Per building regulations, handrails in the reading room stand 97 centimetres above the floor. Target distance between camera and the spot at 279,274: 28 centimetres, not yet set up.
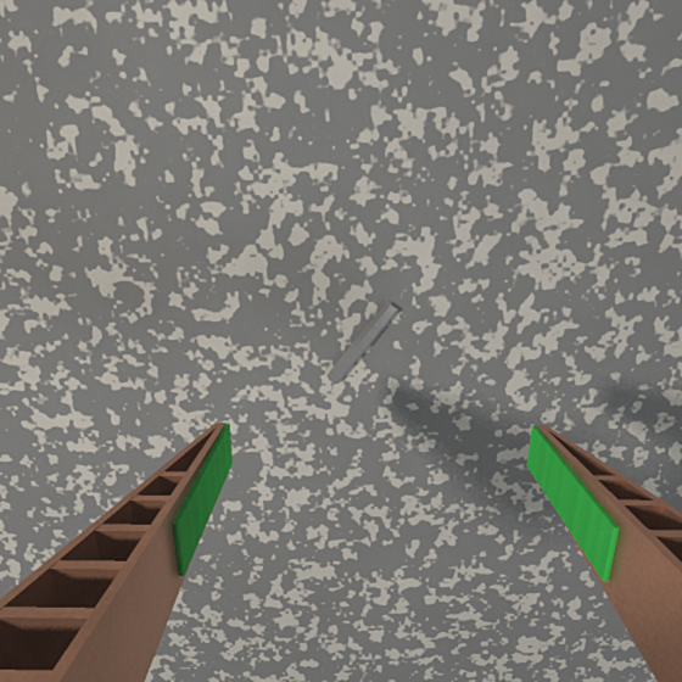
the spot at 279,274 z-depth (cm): 23
